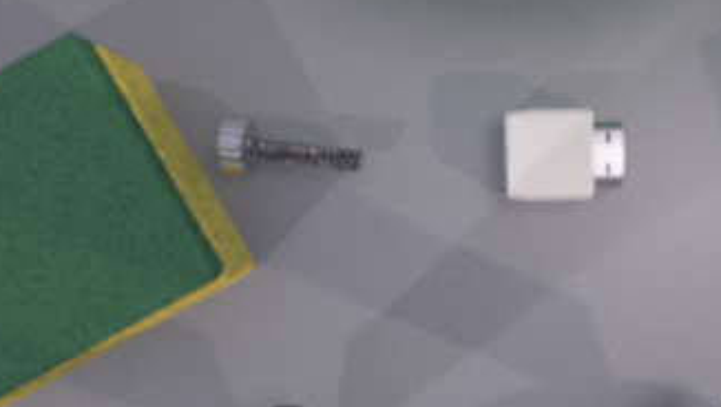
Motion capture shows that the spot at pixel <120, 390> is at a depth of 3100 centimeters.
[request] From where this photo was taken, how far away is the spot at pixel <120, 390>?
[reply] About 18 centimeters, going by the photo. Is 3100 centimeters a typo?
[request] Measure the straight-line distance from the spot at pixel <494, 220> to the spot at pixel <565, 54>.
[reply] 5 centimeters or so.
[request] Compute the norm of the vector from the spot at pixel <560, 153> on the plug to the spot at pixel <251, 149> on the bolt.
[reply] Just about 8 centimeters.
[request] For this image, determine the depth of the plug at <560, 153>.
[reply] I'd estimate 15 centimeters.
